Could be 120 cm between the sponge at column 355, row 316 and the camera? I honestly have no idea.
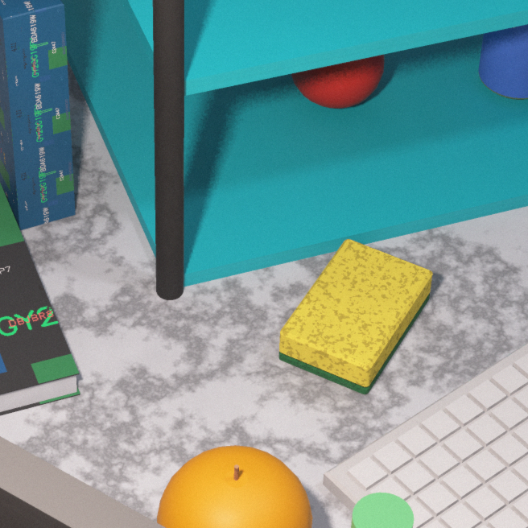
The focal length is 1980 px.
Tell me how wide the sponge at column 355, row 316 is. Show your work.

Depth ≈ 120.3 cm
Edge pixels: (311, 286), (399, 343)
Size in the image = √((399 − 311)² + (343 − 286)²) = 105 px
Physical size = depth × size in the image / focal length = 120.3 × 105 / 1980 = 6.4 cm
